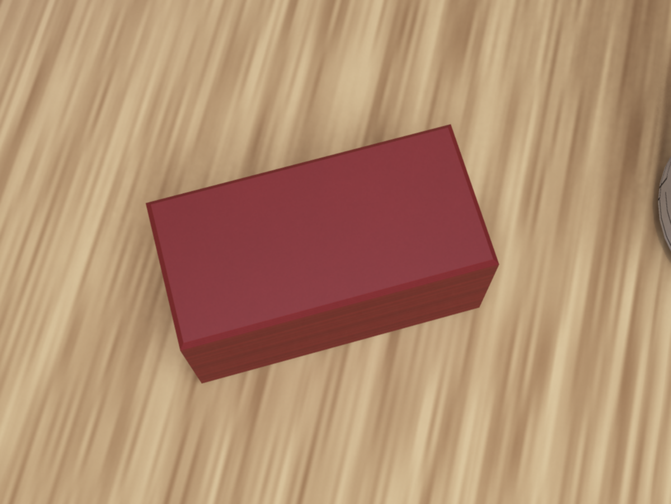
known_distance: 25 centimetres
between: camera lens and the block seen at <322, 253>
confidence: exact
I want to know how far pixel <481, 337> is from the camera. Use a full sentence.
In camera coordinates, pixel <481, 337> has a depth of 28.6 centimetres.
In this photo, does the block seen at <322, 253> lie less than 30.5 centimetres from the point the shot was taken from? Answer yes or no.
Yes
